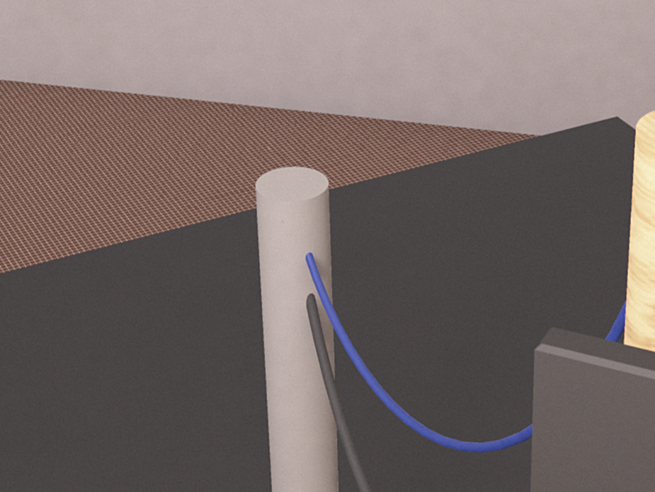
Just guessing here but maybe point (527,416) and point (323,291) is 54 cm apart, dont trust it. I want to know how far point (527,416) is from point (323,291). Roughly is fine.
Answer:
~39 cm
